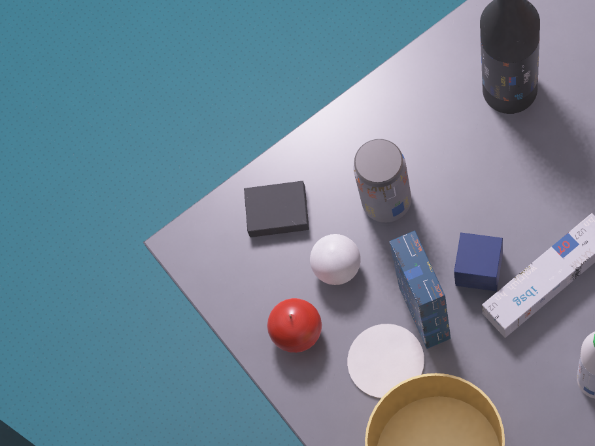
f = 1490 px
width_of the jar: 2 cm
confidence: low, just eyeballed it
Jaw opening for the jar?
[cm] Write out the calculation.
Depth ≈ 189.9 cm
Endpoints: (358, 186), (407, 174)
Span in the image = √((407 − 358)² + (186 − 174)²) = 50 px
True span = depth × span in the image / focal length = 189.9 × 50 / 1490 = 6.4 cm
